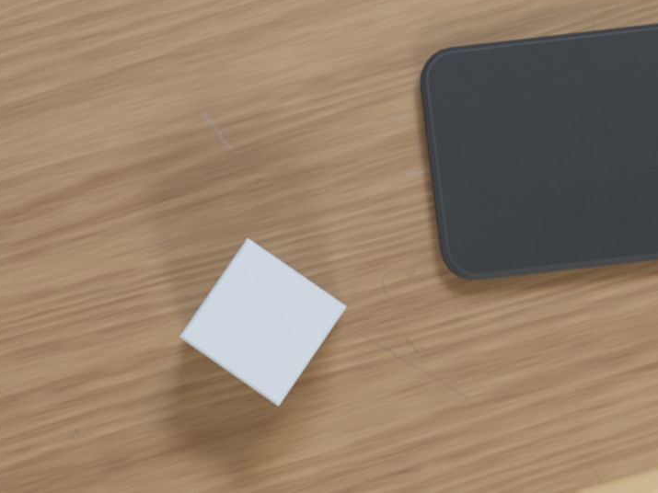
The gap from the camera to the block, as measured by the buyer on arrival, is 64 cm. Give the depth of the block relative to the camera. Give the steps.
Depth = 64.0 cm (as stated)
Answer: 64.0 cm
